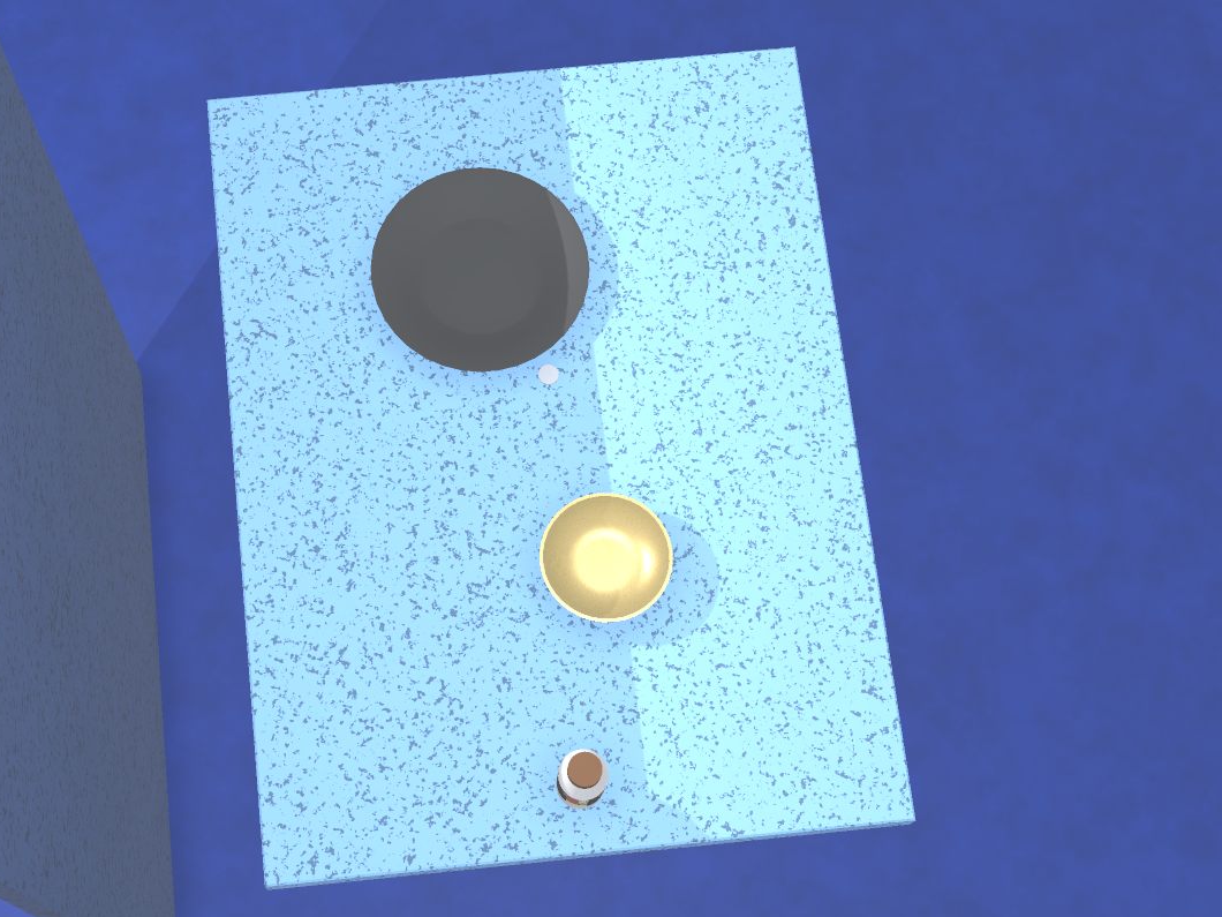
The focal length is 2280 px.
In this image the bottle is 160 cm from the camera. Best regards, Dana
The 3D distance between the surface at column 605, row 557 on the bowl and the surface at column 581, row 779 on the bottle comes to 19 cm.
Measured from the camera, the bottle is 160 cm away.
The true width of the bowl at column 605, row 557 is 10 cm.
